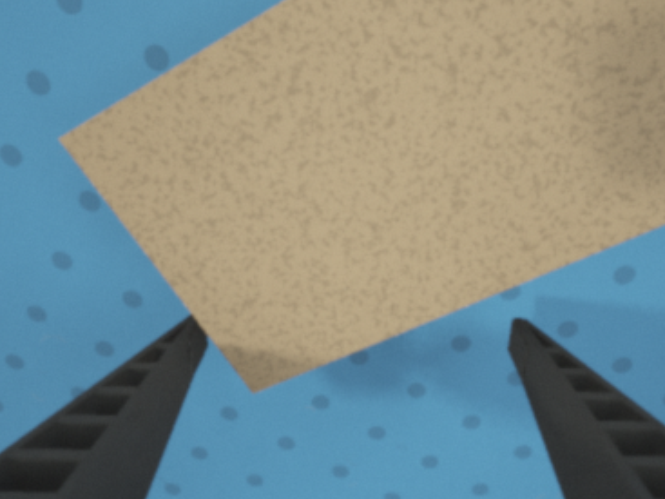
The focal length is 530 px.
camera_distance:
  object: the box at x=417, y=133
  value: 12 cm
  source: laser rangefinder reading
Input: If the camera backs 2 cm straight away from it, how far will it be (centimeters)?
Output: 14 cm
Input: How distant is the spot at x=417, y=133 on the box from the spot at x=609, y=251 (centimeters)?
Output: 10 cm
